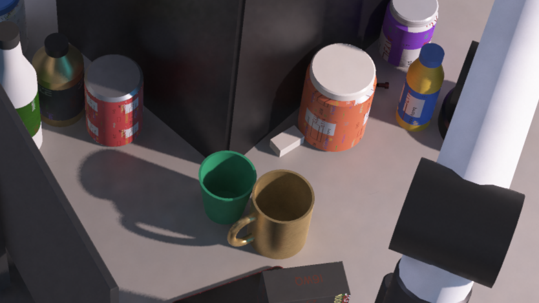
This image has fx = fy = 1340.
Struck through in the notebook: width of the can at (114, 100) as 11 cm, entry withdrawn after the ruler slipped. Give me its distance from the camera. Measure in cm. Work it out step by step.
True span ≈ 7.1 cm
Opposite edges: (85, 100), (142, 100)
Apparent span = 142 - 85 = 57 px
Distance = focal length * true span / apparent span = 1340 * 7.1 / 57 = 166.9 cm
